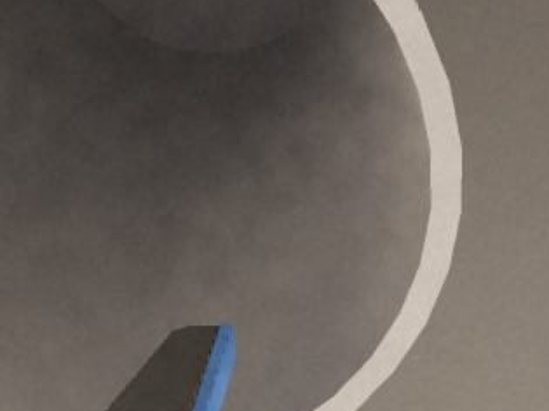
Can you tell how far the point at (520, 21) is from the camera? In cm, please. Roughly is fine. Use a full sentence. Relative to the camera, the point at (520, 21) sits at a depth of 21 cm.
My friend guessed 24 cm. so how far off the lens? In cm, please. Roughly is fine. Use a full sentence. Relative to the camera, the point at (520, 21) sits at a depth of 21 cm.
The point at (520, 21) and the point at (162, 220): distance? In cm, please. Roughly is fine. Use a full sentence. The Euclidean distance from the point at (520, 21) to the point at (162, 220) measures 8 cm.
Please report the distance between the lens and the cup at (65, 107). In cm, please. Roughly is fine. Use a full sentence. The camera depth at the cup at (65, 107) is 19 cm.
